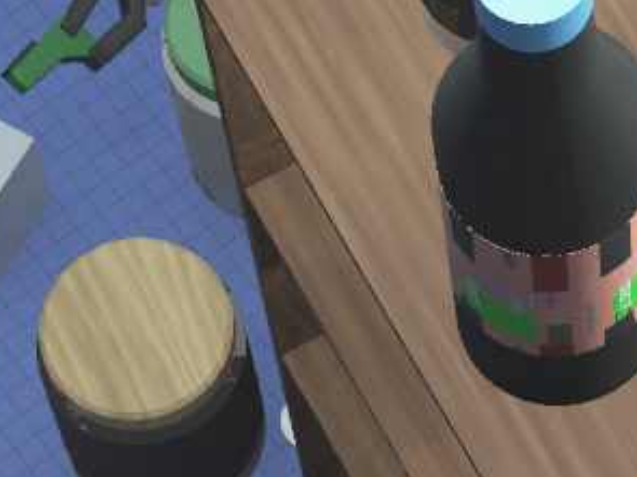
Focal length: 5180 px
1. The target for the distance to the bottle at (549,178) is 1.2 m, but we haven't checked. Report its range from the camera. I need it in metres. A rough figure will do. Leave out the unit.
1.4
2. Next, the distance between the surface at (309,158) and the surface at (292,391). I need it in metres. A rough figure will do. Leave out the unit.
0.3
